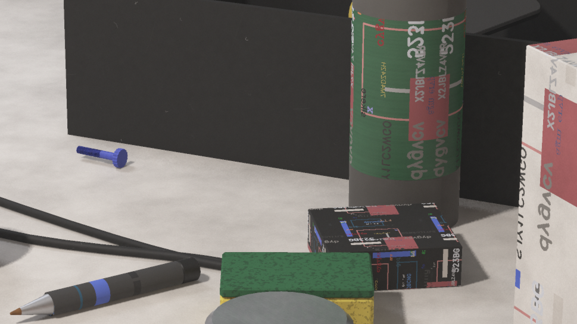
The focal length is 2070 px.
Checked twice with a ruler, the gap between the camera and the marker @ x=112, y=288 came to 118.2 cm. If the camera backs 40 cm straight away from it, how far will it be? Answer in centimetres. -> 158.2 cm
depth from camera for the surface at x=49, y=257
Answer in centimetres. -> ~125.4 cm
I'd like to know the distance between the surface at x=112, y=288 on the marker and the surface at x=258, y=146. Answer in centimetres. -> ~25.5 cm
